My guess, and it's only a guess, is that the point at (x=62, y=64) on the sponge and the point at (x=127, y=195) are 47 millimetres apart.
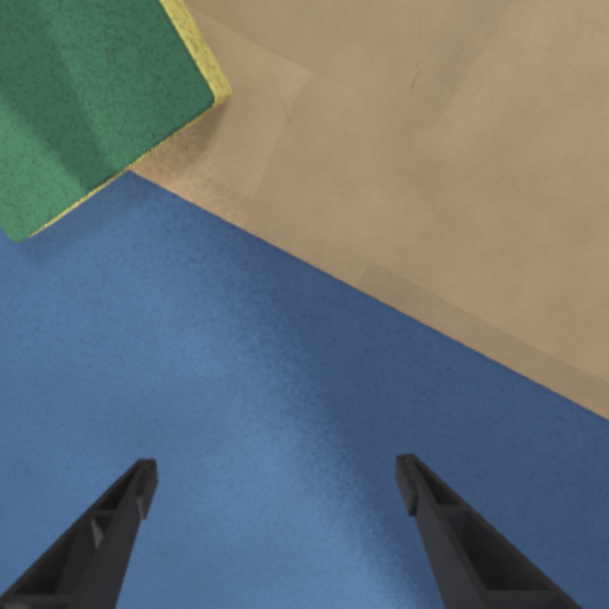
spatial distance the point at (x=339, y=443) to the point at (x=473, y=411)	70 millimetres
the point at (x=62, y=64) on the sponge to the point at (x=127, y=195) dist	61 millimetres
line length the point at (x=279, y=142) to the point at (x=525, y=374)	145 millimetres
